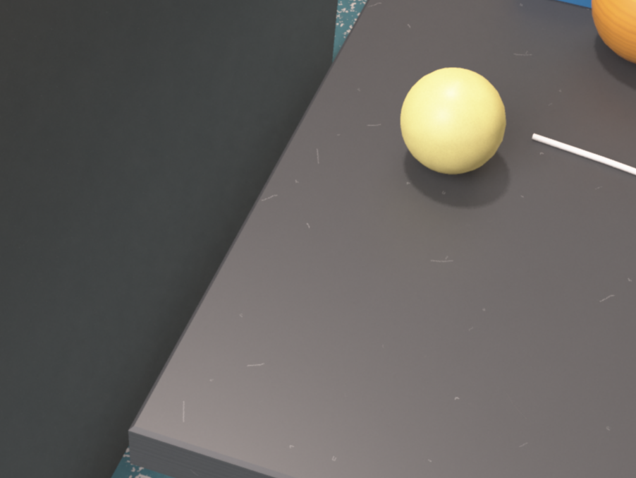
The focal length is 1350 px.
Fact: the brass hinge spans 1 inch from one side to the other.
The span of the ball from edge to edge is 2.2 inches.
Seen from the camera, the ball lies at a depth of 27.5 inches.
